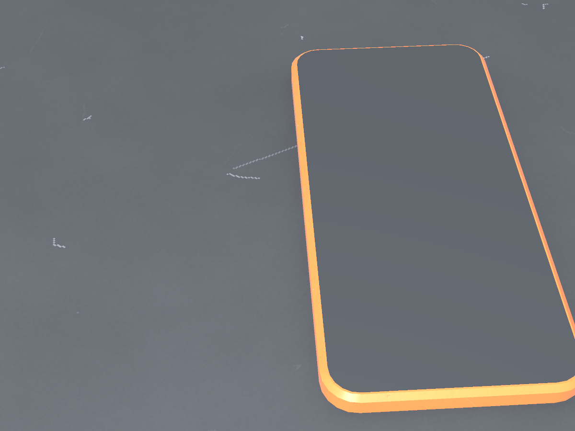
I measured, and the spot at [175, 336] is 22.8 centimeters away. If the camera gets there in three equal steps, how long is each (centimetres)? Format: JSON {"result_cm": 7.6}
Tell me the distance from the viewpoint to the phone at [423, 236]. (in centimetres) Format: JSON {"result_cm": 24}
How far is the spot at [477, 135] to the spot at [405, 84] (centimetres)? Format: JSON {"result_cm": 3.3}
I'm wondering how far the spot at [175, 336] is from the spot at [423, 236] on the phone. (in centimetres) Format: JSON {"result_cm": 7.5}
